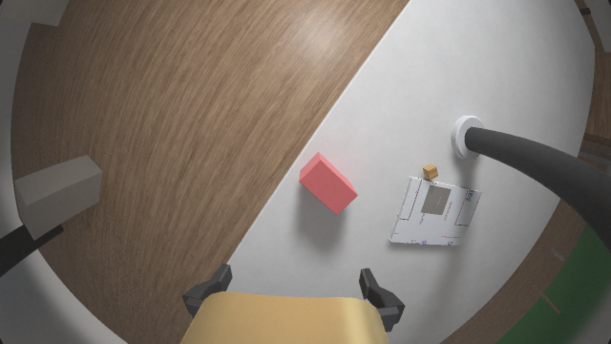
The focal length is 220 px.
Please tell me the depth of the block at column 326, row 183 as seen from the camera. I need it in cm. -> 31.3 centimeters from the camera.
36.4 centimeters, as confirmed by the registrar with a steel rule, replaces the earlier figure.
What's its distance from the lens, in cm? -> Depth: 36.4 centimeters.
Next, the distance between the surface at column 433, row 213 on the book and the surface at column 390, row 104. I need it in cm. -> Straight line: 27.2 centimeters.
